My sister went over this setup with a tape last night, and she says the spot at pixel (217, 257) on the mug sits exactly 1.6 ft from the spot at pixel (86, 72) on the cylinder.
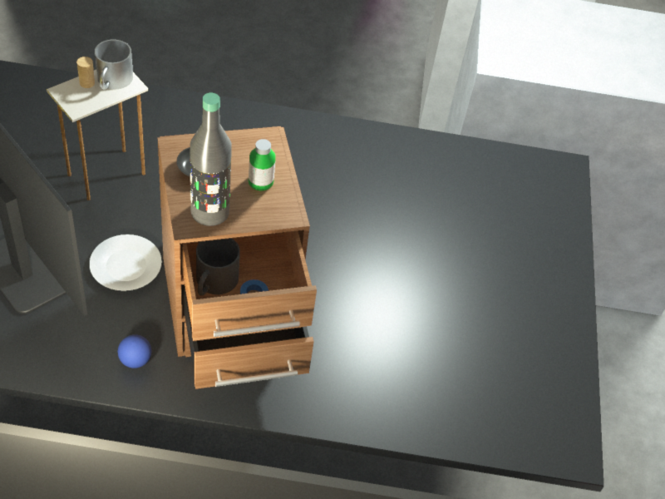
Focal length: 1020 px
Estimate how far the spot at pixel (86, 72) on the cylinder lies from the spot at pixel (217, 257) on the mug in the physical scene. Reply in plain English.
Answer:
No need to estimate: it's 1.6 ft.
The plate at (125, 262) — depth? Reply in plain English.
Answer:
6.6 ft.
